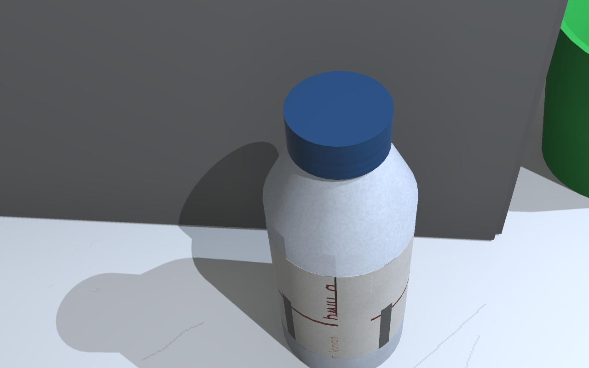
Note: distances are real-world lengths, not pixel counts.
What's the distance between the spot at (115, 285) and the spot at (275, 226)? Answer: Around 117 mm.
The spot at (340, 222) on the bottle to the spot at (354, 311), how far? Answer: Around 42 mm.
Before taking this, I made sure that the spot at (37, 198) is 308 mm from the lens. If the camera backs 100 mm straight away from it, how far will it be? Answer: 408 mm.
